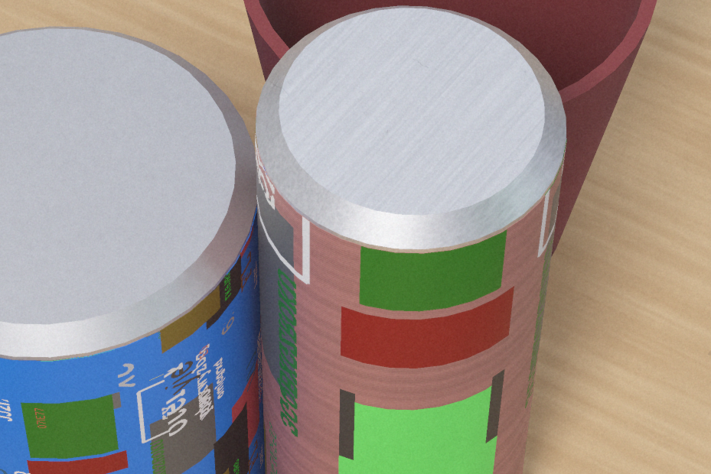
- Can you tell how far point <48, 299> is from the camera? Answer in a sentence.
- The depth of point <48, 299> is 42.7 cm.
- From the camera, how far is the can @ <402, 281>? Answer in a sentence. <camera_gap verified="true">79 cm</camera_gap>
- The can @ <402, 281> sits 79 cm from the camera.
